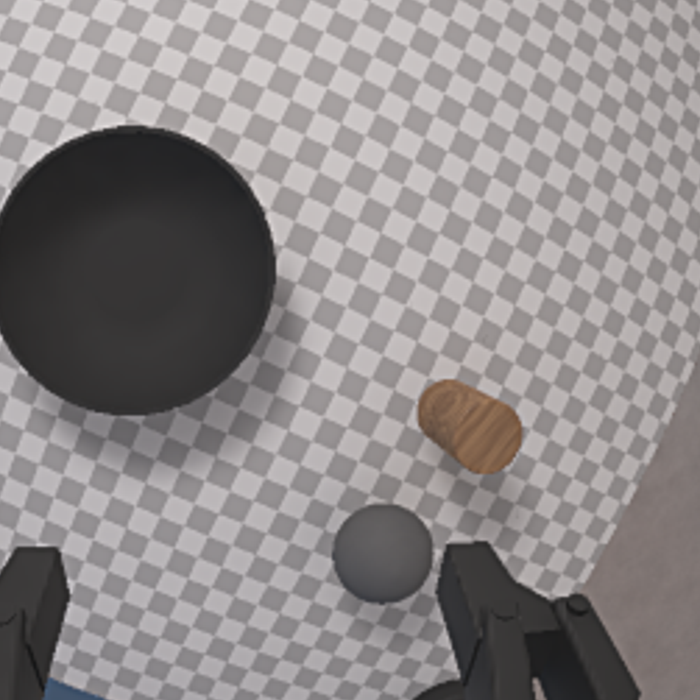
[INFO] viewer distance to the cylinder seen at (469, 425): 32.6cm
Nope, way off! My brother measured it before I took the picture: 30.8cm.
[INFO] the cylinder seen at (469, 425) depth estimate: 30.8cm
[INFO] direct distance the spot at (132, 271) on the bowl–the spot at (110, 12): 13.9cm
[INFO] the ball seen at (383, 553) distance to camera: 31.8cm
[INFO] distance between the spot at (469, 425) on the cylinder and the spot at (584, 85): 21.4cm
